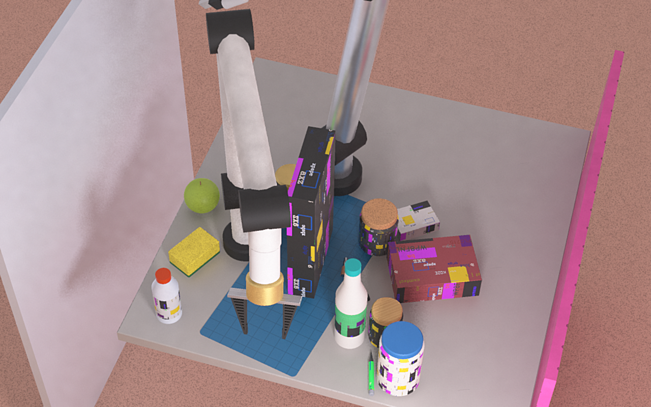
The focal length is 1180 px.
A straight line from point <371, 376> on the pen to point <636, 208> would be 4.6ft long.
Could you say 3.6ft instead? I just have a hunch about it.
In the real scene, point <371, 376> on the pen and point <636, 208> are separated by 4.6ft, point to point.
